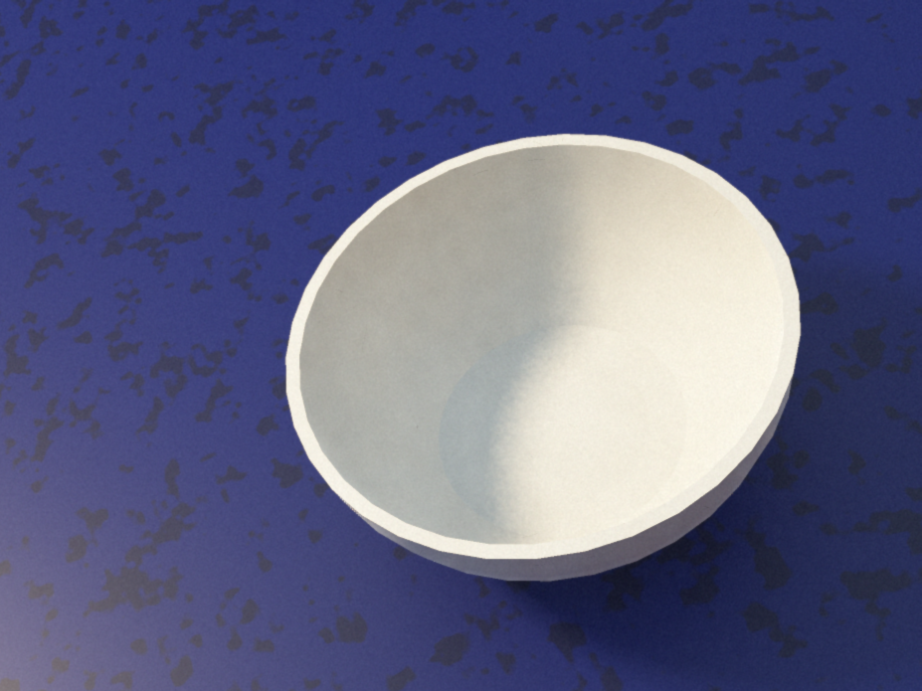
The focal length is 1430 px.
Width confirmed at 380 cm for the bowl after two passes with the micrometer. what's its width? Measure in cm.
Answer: That 380 cm doesn't fit this picture. I'd estimate 10.4 cm.
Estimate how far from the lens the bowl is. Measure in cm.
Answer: About 33.5 cm.
